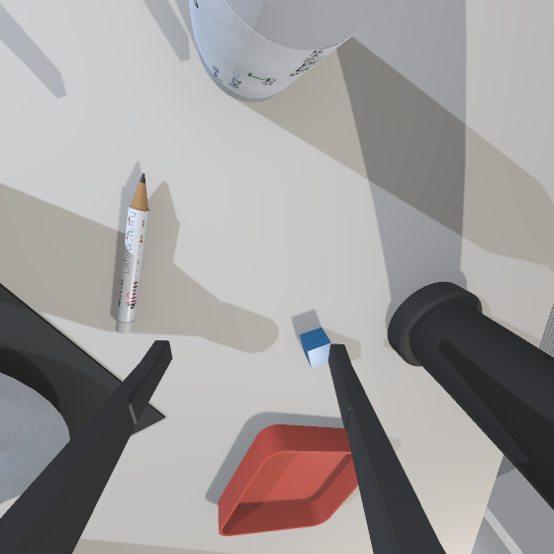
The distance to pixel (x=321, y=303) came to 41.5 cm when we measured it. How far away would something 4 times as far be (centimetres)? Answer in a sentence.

It works out to 166 centimetres.

